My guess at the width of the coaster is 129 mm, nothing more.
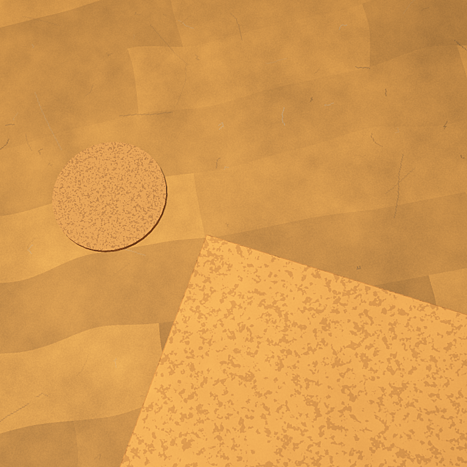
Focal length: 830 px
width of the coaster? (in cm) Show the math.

Depth ≈ 60.5 cm
Opposite edges: (68, 237), (150, 156)
Apparent span = √((150 - 68)² + (237 - 156)²) = 115 px
True span = depth · apparent span / focal length = 60.5 · 115 / 830 = 8.4 cm
